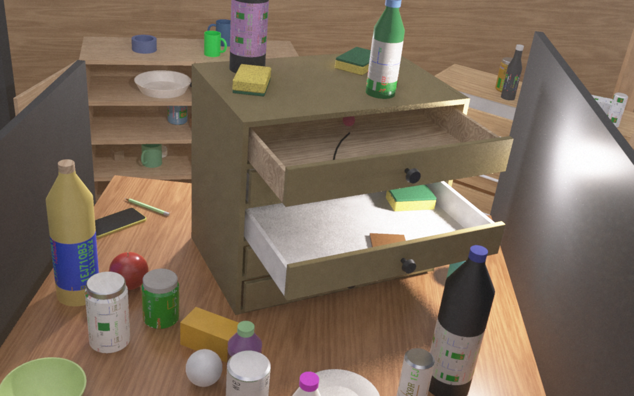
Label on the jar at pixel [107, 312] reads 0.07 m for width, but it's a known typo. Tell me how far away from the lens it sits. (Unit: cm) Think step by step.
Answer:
Actual size ≈ 7.4 cm
Endpoints: (87, 313), (128, 311)
Size in the image = √((128 − 87)² + (313 − 311)²) = 41 px
Focal length ≈ 710 px
Distance from the camera = focal length × actual size ÷ size in the image = 710 × 7.4 ÷ 41 = 128.1 cm
